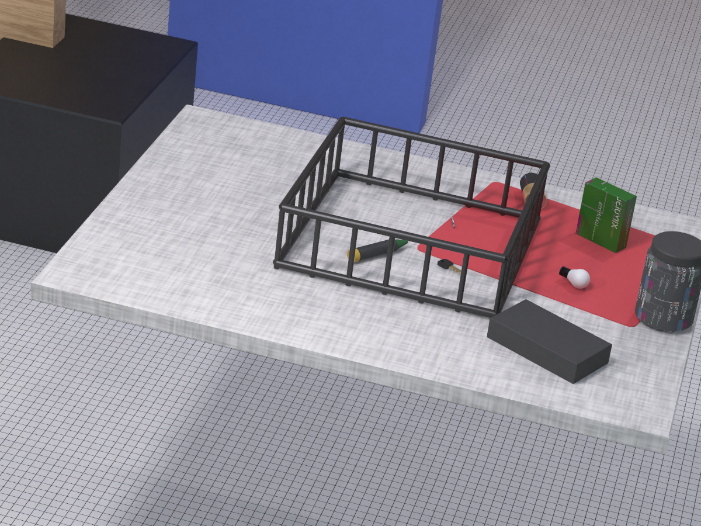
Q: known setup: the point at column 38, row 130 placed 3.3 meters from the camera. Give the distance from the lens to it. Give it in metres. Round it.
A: 3.3 meters
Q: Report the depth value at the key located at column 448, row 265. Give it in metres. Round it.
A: 2.4 meters
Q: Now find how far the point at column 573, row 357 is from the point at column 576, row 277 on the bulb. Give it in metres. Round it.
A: 0.2 meters
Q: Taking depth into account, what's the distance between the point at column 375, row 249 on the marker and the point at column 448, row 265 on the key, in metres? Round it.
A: 0.1 meters
